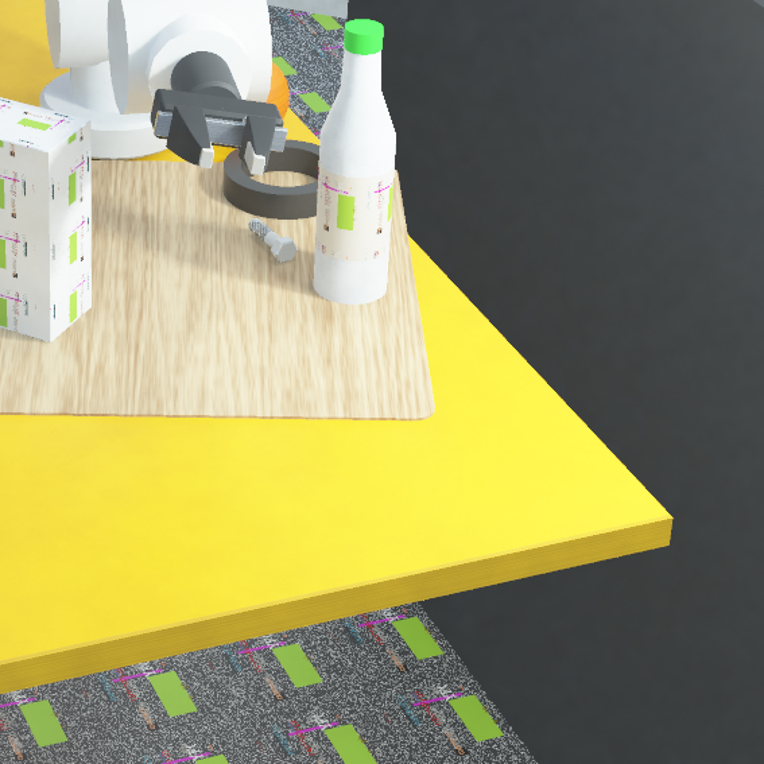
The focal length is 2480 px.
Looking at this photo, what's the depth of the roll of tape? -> 2.12m
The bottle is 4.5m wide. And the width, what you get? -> Roughly 0.06m. The 4.5m figure must have the wrong number or unit.
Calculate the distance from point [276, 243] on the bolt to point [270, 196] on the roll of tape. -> 0.07m
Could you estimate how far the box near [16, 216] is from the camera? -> 1.9m
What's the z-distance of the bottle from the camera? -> 1.95m
